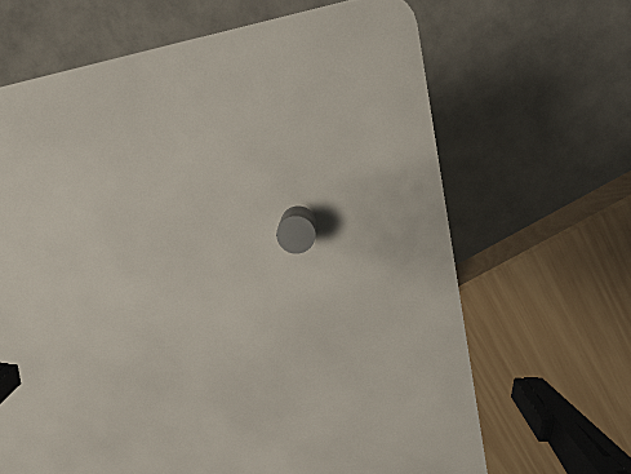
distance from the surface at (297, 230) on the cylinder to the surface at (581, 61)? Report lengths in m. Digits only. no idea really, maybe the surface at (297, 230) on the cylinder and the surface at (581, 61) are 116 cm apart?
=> 1.159
